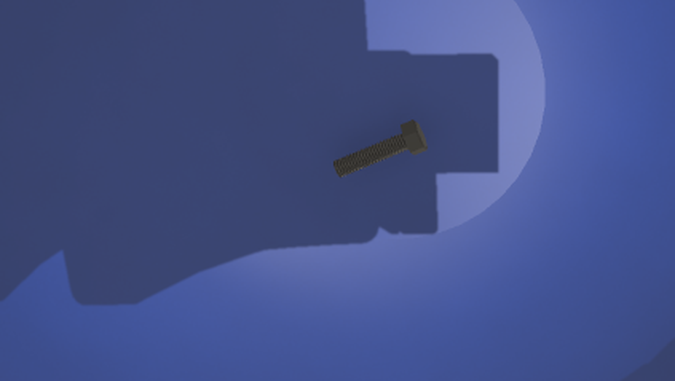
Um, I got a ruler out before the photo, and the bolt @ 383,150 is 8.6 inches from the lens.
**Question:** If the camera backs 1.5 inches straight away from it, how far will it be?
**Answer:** 10.1 inches

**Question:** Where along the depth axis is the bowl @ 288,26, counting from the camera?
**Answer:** 8.5 inches

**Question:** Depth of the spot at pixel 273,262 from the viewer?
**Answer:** 9.3 inches

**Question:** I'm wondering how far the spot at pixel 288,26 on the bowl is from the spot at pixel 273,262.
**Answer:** 2.5 inches

